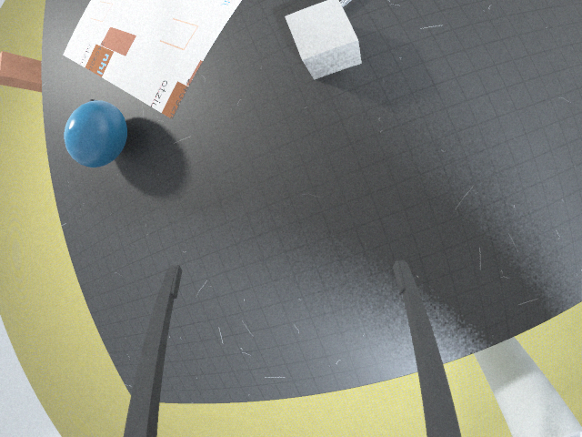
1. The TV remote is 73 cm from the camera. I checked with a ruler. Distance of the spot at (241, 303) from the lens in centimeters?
26.9
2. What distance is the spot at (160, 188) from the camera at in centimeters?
28.2
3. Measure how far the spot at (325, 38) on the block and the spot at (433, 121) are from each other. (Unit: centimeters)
10.5
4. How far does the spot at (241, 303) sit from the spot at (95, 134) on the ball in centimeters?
21.6
